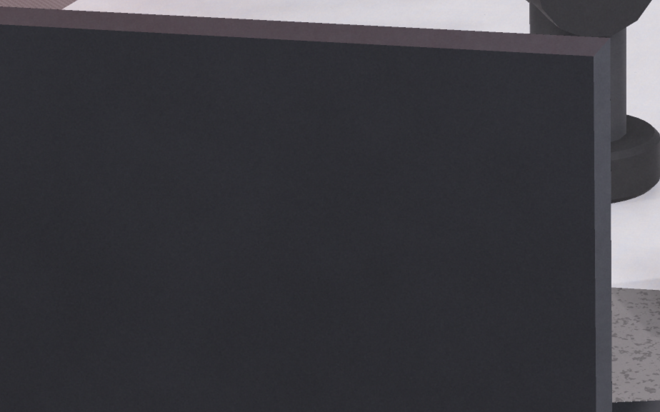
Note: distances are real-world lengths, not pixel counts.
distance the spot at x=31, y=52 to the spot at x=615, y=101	95.5 centimetres.
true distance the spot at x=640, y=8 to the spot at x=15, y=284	91.2 centimetres.
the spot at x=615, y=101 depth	170.7 centimetres.
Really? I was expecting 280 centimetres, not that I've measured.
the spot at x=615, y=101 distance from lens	170.7 centimetres.
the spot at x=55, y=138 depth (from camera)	80 centimetres.
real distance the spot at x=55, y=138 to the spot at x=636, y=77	122.3 centimetres.
